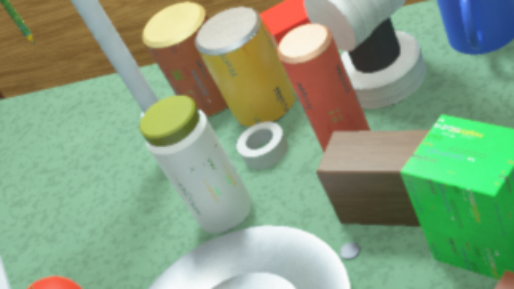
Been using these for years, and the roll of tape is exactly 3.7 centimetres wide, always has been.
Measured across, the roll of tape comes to 3.7 centimetres.
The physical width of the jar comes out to 4.6 centimetres.
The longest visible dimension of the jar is 11.3 centimetres.
